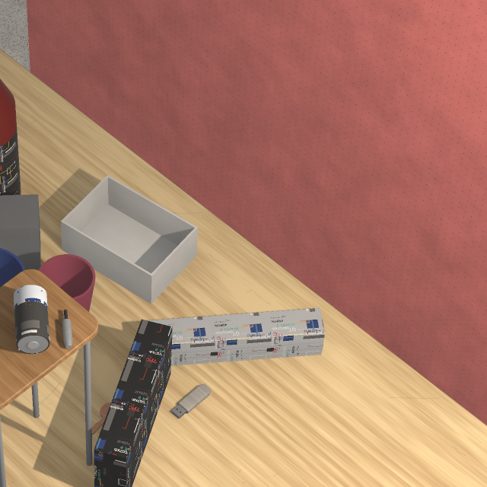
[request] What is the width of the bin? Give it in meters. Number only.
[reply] 0.15
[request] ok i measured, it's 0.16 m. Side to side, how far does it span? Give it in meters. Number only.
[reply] 0.16
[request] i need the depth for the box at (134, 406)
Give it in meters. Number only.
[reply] 2.12
